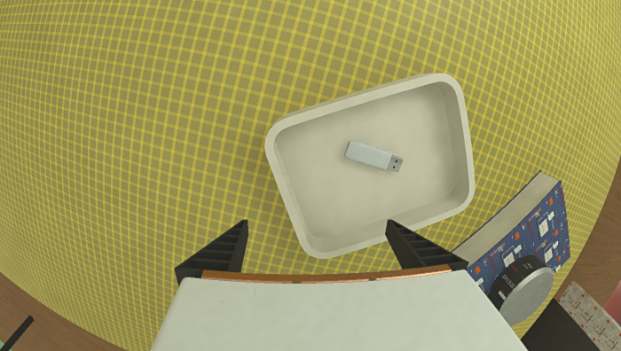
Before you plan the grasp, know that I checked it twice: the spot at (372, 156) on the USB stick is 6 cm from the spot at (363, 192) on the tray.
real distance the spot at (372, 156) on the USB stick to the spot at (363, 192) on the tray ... 6 cm
